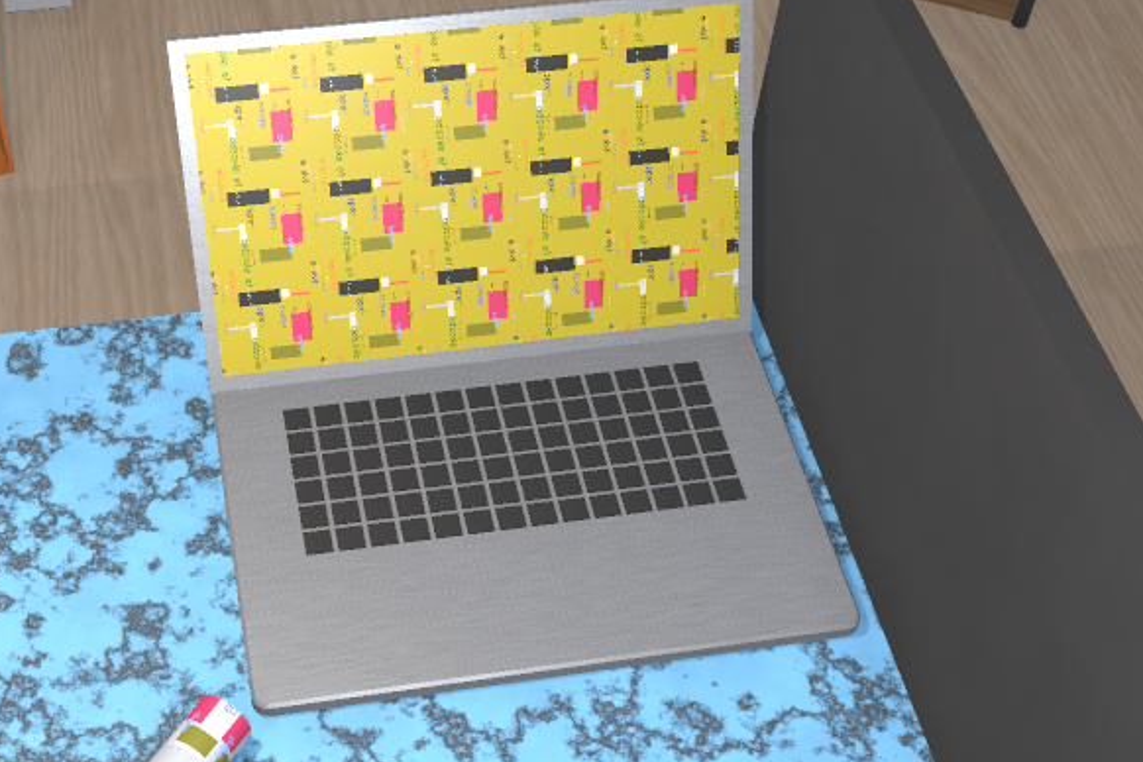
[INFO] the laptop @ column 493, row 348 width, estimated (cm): 34.7
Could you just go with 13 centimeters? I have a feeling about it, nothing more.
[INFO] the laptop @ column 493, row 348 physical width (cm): 34.7
